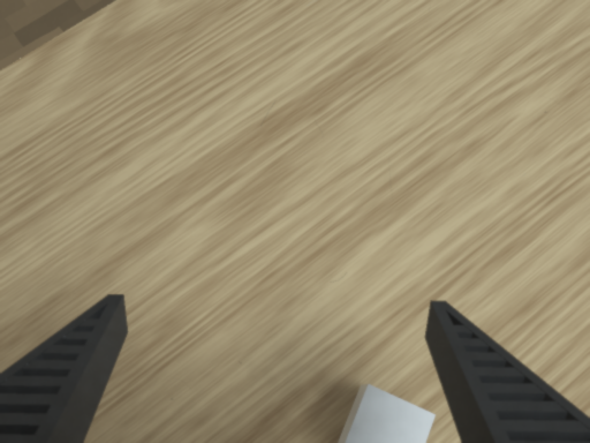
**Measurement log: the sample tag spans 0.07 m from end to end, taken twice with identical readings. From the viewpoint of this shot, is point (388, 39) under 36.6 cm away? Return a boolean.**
true

